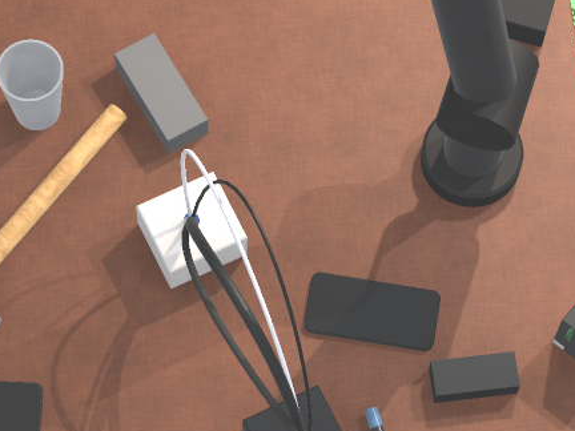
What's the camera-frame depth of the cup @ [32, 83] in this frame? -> around 2.75 meters
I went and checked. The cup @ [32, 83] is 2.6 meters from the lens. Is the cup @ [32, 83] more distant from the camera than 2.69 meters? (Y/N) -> N
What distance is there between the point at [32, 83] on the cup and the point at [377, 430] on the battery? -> around 0.53 meters
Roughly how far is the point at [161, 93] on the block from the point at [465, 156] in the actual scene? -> around 0.33 meters
